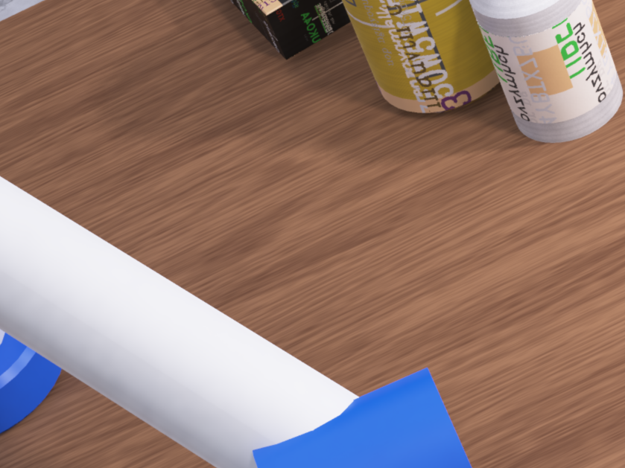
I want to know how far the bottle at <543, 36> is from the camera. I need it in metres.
1.53
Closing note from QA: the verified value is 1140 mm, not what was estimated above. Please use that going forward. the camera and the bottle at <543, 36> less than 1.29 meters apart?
yes
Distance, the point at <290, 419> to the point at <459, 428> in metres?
0.14
